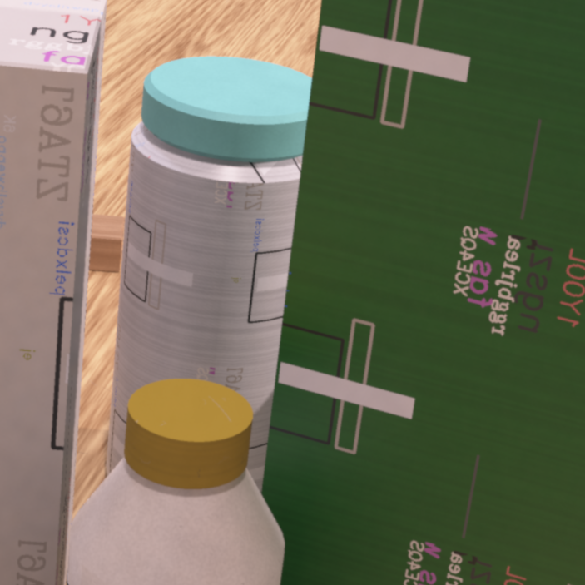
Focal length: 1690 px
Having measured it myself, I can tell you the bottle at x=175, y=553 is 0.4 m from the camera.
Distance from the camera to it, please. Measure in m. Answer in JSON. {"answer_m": 0.4}
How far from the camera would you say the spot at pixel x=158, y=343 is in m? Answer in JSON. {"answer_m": 0.544}
